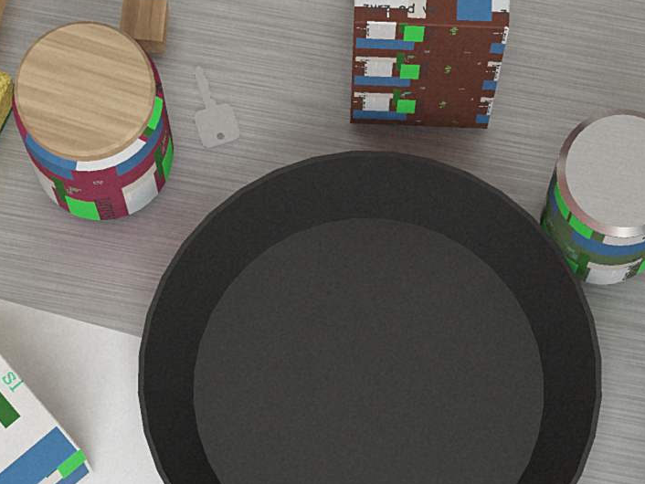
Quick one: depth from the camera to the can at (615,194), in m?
1.41

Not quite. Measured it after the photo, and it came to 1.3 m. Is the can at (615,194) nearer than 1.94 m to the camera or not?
Yes

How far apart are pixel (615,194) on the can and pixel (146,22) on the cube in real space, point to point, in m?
0.26

